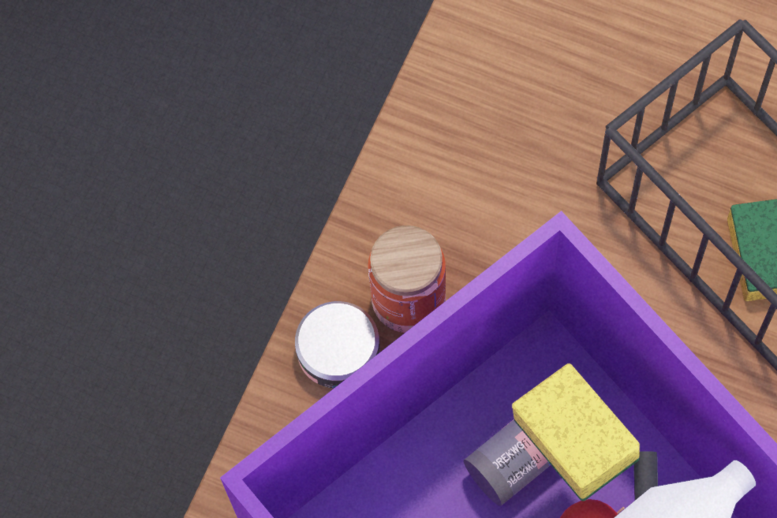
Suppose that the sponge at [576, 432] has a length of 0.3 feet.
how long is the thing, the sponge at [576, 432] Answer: It's 0.3 feet long.
